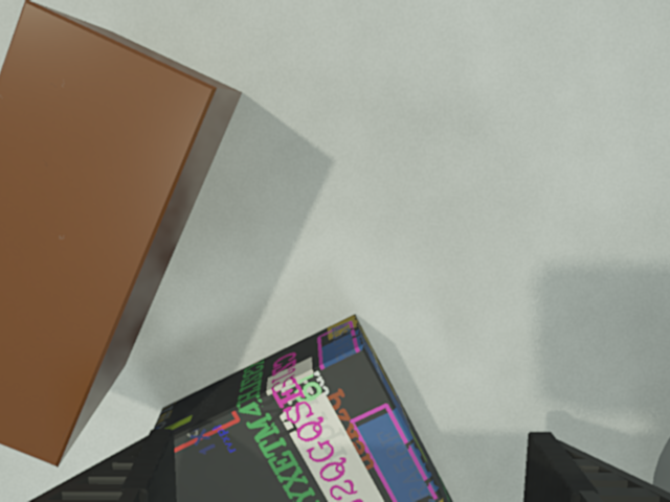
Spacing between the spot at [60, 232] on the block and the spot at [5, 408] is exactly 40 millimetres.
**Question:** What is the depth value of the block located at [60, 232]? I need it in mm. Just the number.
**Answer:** 126

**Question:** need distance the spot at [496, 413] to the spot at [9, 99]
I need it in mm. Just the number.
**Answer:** 157

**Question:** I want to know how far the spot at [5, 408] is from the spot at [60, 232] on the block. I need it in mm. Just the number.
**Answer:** 40

